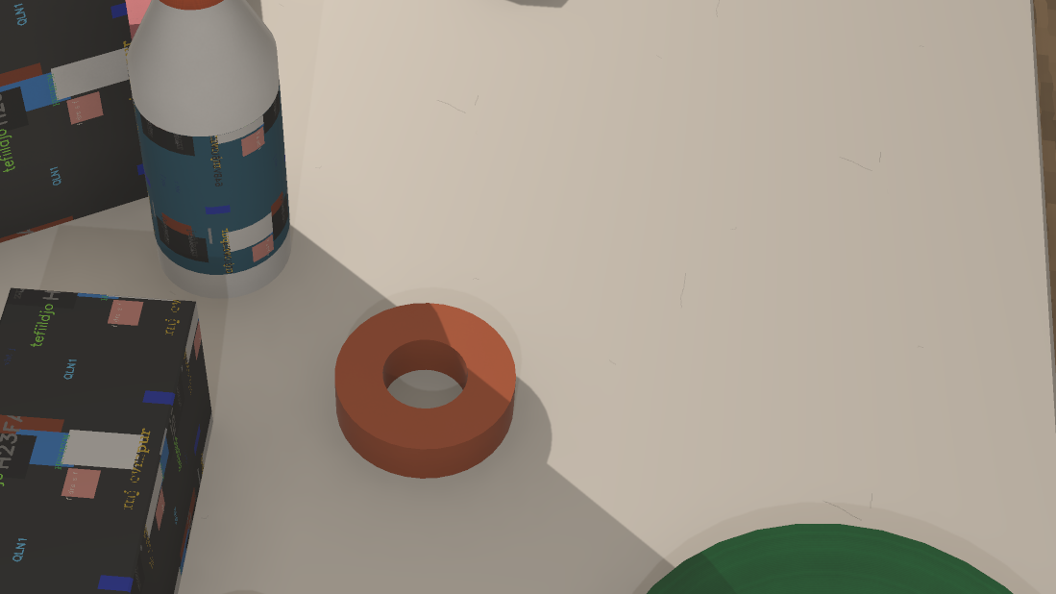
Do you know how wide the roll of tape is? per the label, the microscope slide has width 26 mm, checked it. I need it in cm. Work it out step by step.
Depth ≈ 65.2 cm
Opposite edges: (335, 390), (514, 390)
Span in pixels = 514 - 335 = 179 px
Focal length ≈ 1750 px
Real span = depth * span in pixels / focal length = 65.2 * 179 / 1750 = 6.7 cm
